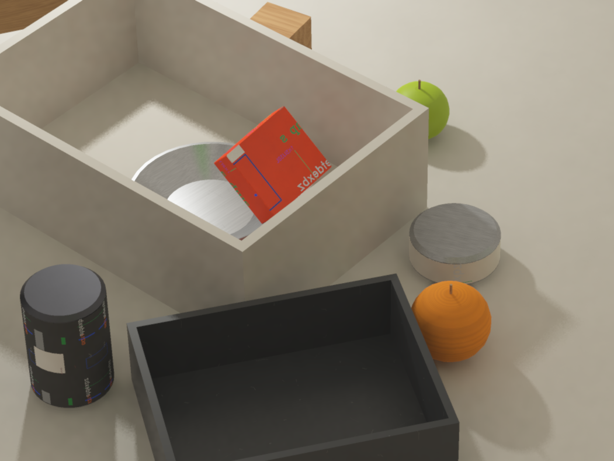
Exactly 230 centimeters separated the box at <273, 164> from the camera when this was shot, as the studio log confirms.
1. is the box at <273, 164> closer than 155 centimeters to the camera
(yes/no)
No
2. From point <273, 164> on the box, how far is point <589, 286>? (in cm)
31 centimeters
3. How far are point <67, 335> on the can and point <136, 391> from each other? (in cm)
10 centimeters
